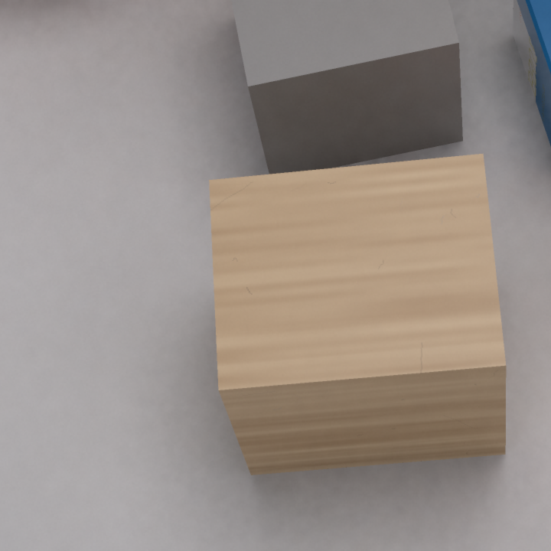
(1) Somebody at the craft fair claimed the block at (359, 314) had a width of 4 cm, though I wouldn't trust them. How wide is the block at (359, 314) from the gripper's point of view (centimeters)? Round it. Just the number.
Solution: 6
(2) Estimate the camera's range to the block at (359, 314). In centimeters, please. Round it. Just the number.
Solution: 40
